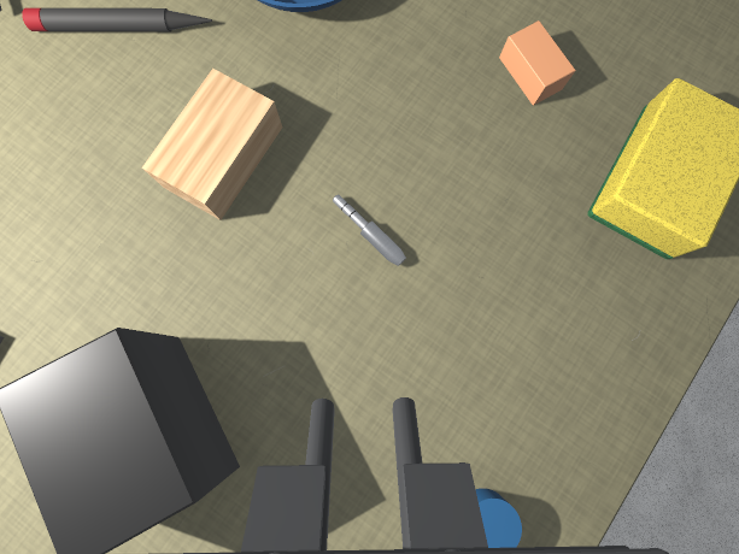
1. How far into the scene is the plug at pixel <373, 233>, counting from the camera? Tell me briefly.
Around 307 millimetres.
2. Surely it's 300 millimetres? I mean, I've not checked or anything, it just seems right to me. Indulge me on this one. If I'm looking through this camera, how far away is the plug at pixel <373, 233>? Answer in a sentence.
Its depth is about 307 millimetres.
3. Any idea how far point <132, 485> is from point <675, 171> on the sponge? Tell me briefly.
approx 347 millimetres
